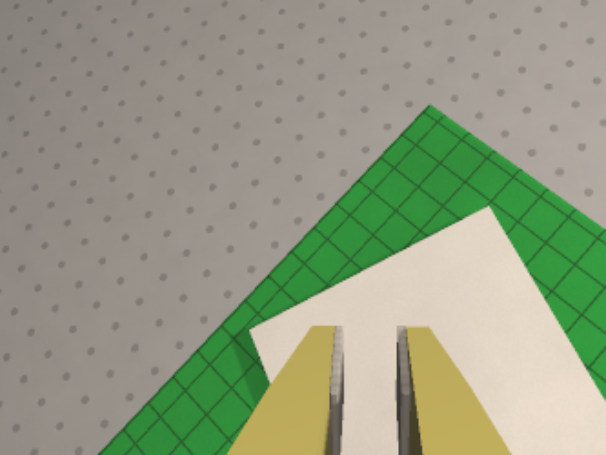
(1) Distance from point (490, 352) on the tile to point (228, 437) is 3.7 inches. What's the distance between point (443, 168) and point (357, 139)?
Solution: Straight line: 41.3 inches.
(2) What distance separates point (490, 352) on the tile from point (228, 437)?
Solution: That's given as 3.7 inches.
